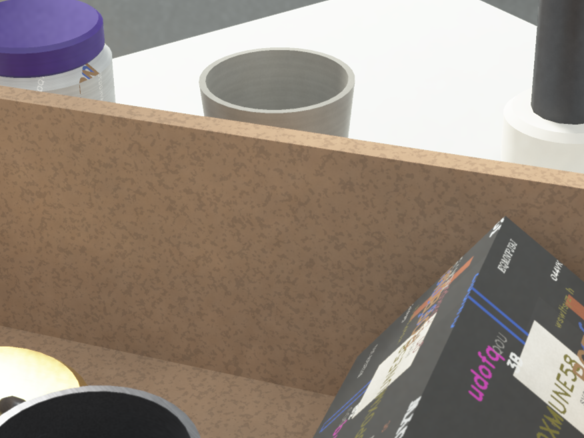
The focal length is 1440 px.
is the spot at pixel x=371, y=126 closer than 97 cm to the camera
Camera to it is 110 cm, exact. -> Nope
